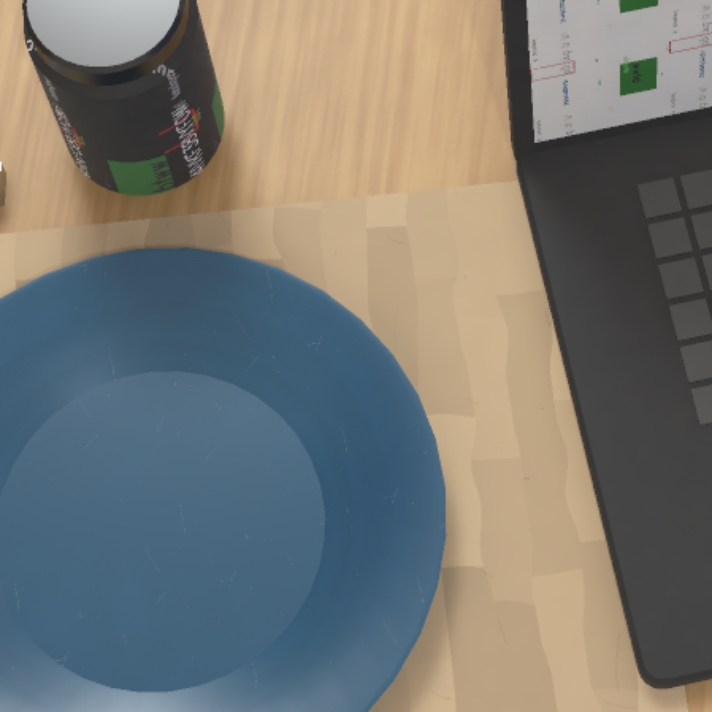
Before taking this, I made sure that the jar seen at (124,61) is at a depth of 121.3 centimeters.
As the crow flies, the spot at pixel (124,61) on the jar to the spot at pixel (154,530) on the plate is 24 centimeters.
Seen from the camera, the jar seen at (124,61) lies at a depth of 121.3 centimeters.
